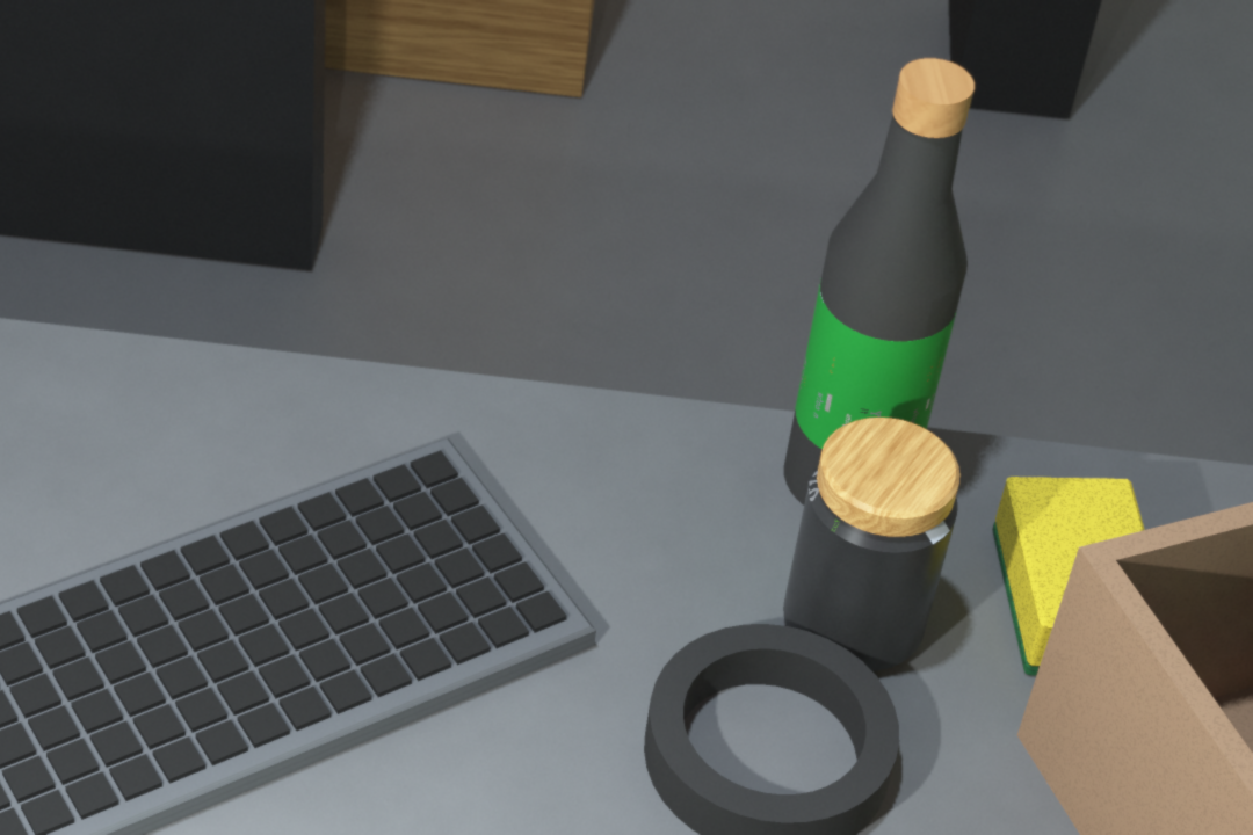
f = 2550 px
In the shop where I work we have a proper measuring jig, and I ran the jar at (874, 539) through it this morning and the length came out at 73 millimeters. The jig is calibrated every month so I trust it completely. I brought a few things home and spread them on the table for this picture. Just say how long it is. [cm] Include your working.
Actual span = 7.3 cm (given)
There's nothing to calculate: the length is 7.3 cm.
